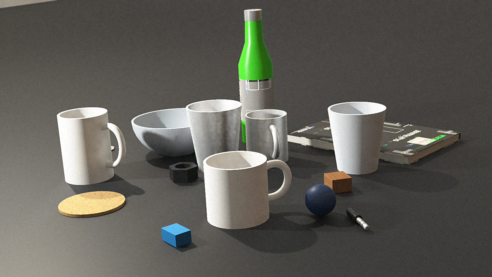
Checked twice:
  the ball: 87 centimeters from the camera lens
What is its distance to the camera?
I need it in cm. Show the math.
Distance ~ 87.0 cm (as stated)
No estimate is needed, so the answer is 87.0 cm.
